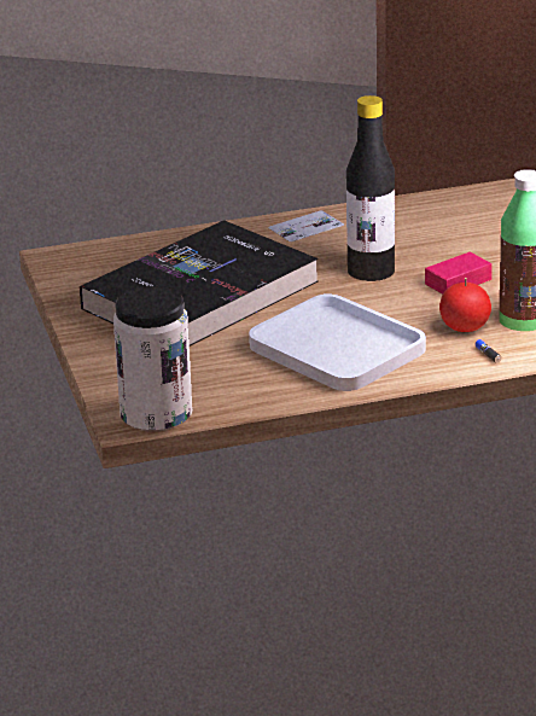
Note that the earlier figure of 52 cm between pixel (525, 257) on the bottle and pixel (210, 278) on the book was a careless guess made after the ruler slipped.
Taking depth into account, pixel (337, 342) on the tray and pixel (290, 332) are 6 cm apart.
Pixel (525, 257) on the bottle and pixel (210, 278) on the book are 39 cm apart.
